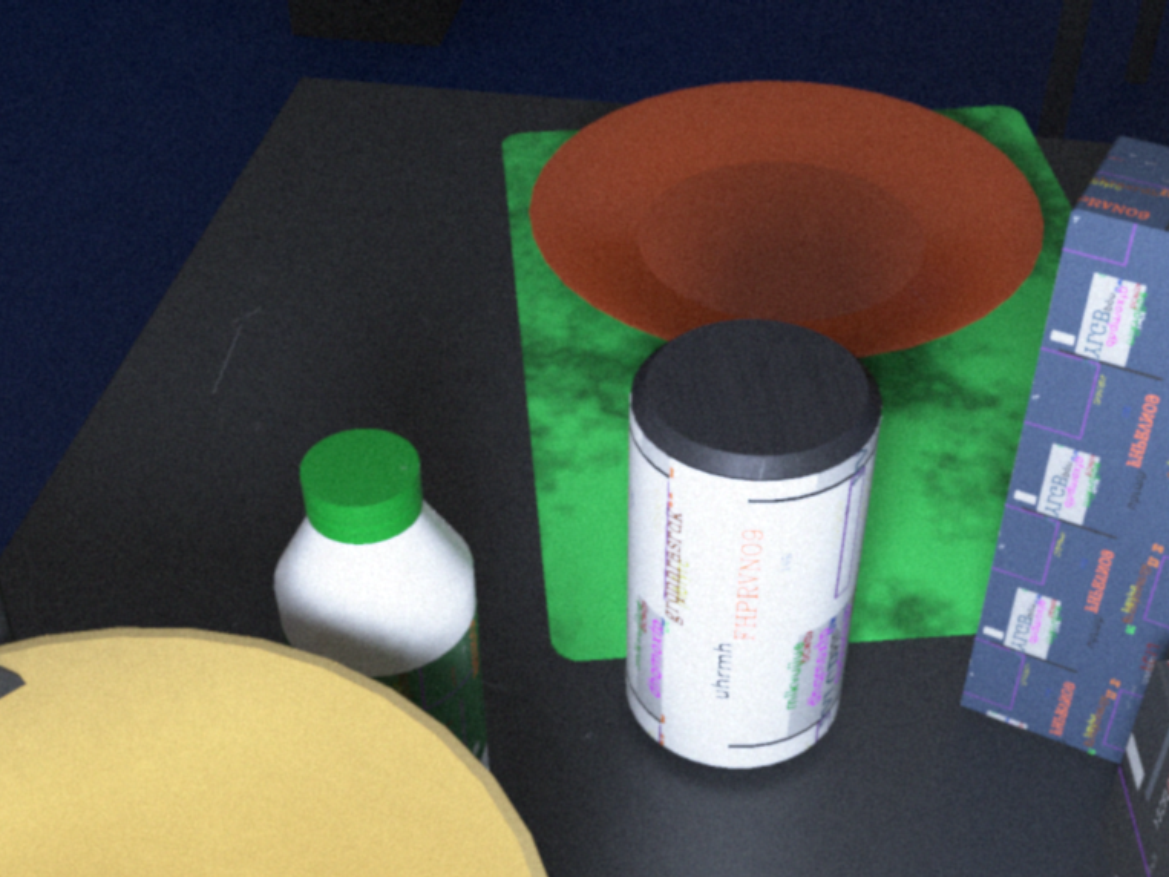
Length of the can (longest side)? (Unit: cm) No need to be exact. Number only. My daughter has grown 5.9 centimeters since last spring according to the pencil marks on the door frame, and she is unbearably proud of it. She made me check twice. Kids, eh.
13
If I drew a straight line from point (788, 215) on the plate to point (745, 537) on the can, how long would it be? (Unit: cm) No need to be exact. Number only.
32
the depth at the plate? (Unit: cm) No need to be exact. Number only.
71
